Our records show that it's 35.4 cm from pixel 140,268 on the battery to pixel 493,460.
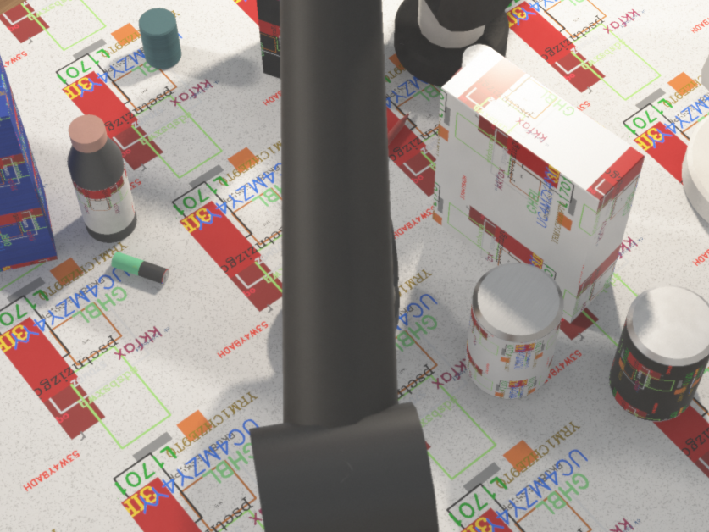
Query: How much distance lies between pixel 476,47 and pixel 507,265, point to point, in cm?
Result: 20.9
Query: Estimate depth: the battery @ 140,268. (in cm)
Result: 132.4
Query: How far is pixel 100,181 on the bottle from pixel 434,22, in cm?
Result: 35.5
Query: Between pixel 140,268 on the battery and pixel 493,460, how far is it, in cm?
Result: 35.4
